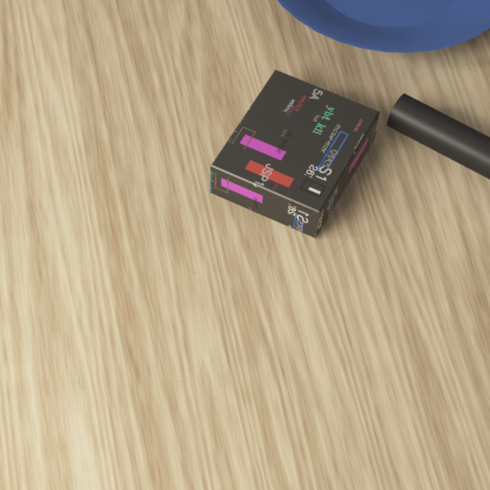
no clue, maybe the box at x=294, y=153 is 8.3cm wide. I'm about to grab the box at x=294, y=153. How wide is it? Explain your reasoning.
Distance ≈ 86.3 cm
Opposite edges: (236, 126), (352, 177)
Size in pixels = √((352 - 236)² + (177 - 126)²) = 127 px
Focal length ≈ 1340 px
Real size = distance × size in pixels / focal length = 86.3 × 127 / 1340 = 8.2 cm
